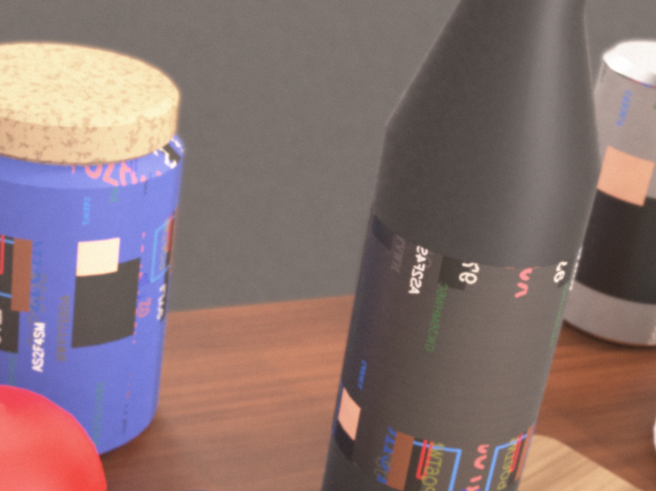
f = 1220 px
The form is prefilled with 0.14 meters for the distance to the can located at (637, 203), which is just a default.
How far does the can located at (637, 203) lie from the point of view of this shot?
0.504 meters
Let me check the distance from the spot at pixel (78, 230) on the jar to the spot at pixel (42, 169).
0.021 meters
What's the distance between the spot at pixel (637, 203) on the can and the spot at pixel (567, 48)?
0.211 meters
